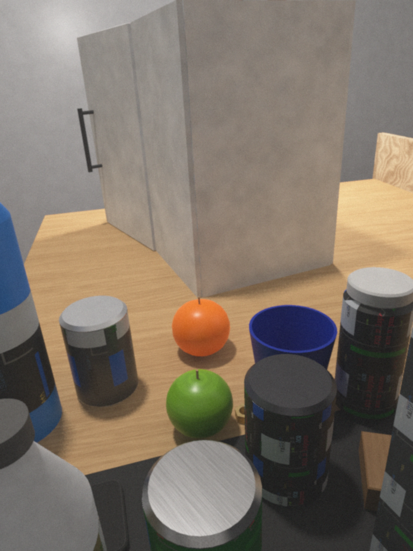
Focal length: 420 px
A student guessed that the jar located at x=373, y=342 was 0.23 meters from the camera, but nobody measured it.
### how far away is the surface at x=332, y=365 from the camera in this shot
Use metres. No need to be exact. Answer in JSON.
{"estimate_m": 0.53}

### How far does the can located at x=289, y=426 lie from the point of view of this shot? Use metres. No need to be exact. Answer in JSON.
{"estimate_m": 0.31}

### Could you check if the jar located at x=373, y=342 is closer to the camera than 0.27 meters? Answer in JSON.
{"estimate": false}

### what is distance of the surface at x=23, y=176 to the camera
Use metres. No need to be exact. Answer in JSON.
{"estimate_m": 2.4}

